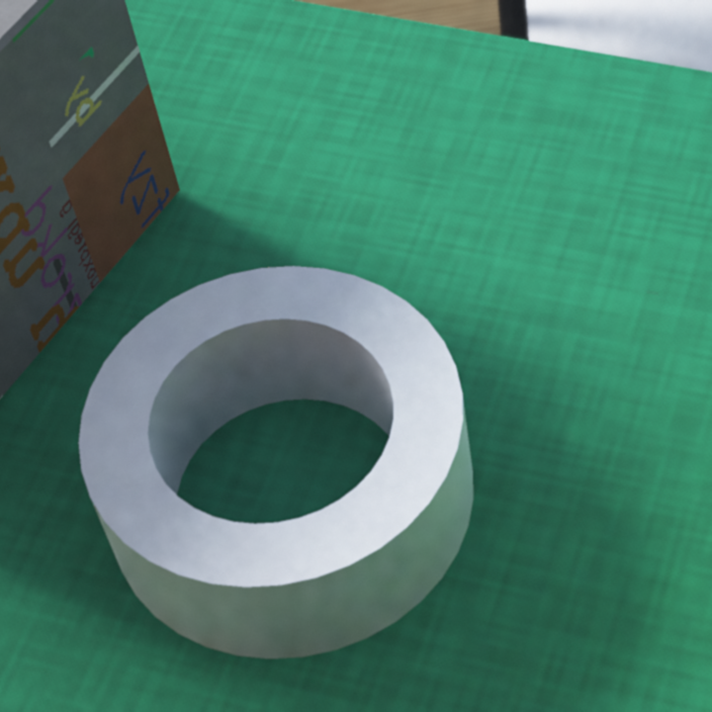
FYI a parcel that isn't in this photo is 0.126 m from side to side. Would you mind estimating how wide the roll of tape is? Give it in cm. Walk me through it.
Depth ~ 25.9 cm
Edge pixels: (101, 522), (462, 402)
Size in pixels = sqrt((462 - 101)**2 + (522 - 402)**2) = 380 px
Focal length ~ 2030 px
Actual size = depth * size in pixels / focal length = 25.9 * 380 / 2030 = 4.8 cm
